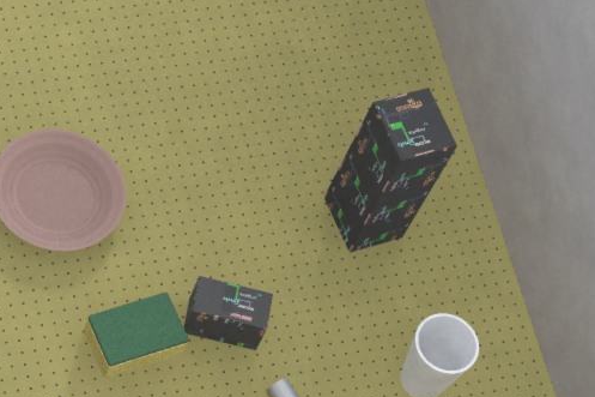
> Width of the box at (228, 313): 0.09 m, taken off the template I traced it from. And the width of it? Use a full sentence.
Measured across, the box at (228, 313) comes to 0.09 m.
